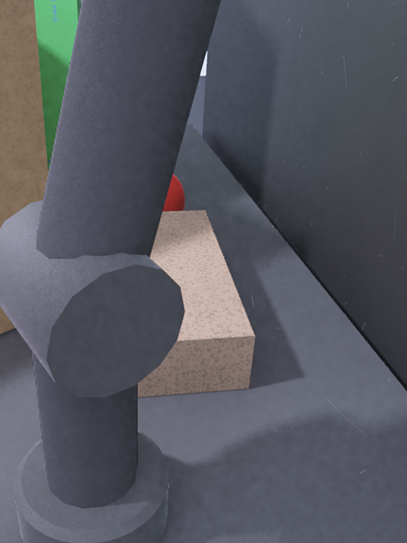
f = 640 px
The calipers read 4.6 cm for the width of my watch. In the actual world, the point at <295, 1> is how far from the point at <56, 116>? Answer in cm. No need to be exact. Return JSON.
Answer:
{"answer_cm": 24}
